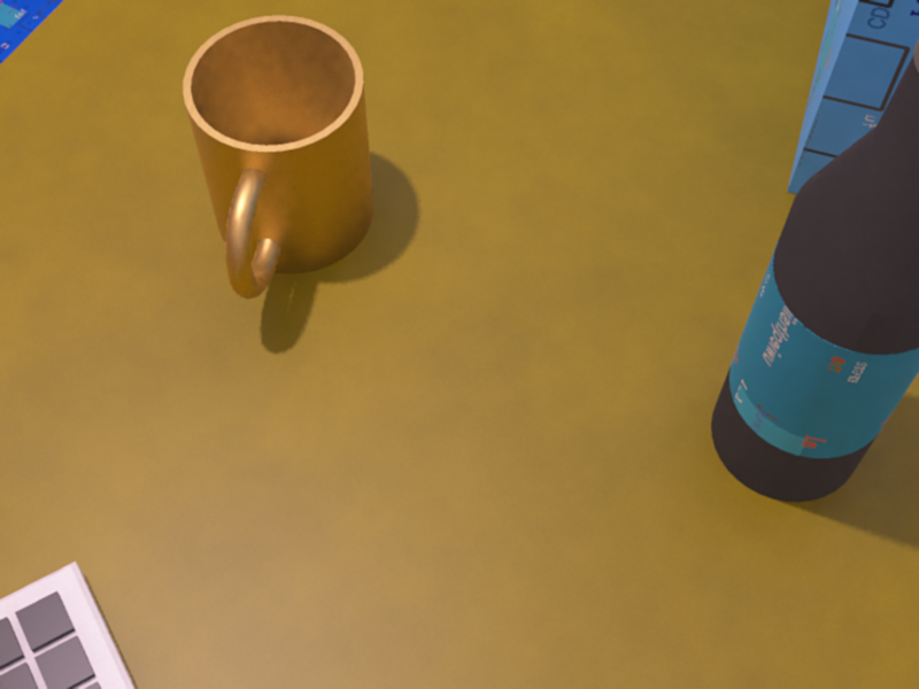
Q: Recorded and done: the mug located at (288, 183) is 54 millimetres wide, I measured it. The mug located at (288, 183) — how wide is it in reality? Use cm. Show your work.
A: Real size ≈ 5.4 cm (your figure)
No estimate is needed, so the answer is 5.4 cm.
